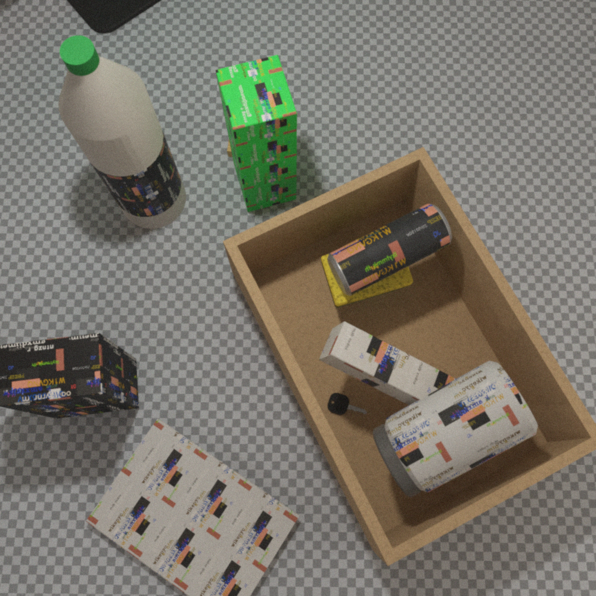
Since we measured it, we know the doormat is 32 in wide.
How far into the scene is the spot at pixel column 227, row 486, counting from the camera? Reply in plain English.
The range from the camera to the spot at pixel column 227, row 486 is 29.1 in.
